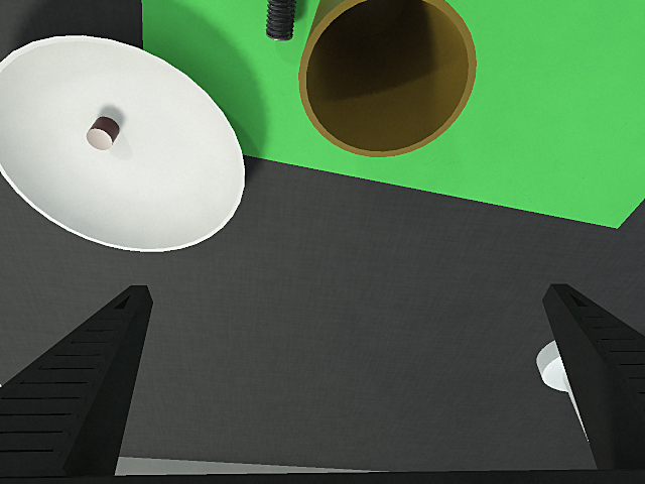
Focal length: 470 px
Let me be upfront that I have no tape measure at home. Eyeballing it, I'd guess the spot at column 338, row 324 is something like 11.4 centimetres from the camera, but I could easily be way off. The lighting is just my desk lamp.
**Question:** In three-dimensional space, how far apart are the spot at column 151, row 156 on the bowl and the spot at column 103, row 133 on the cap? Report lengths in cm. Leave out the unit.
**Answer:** 3.8

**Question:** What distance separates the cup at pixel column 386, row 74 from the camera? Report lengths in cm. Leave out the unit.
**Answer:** 24.4

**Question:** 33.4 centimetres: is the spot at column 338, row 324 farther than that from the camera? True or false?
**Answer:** true

